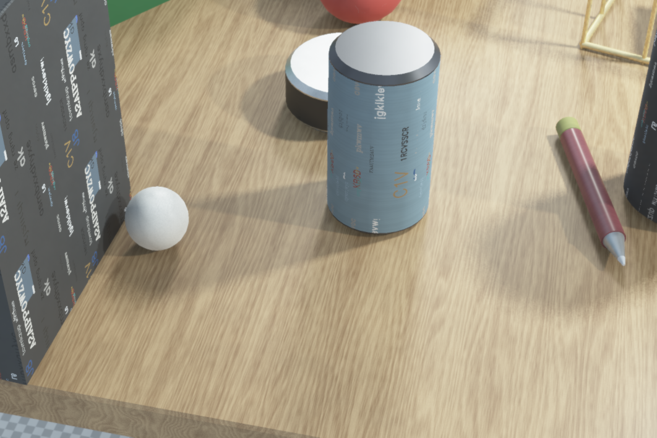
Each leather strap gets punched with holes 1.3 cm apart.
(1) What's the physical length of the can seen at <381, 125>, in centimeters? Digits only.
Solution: 13.3
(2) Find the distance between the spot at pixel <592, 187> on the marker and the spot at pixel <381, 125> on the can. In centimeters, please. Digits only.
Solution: 16.1
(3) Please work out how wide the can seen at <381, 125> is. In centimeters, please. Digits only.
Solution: 6.4
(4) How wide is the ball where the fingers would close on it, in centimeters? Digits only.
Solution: 3.9
